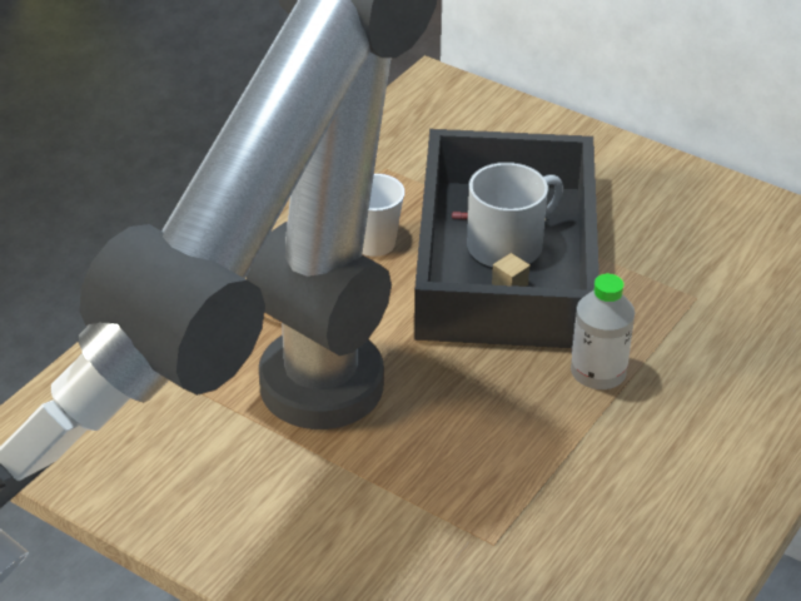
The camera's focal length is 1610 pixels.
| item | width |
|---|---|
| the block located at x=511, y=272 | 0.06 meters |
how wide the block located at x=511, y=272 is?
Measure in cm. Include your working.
True span = 6.0 cm, as given
So the width is 6.0 cm.
